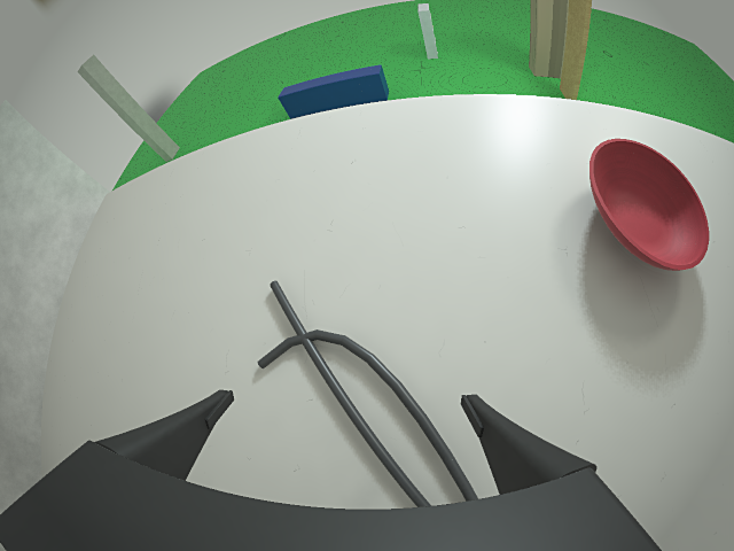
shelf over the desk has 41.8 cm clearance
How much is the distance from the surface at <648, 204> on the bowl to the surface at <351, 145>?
Roughly 26.7 cm.
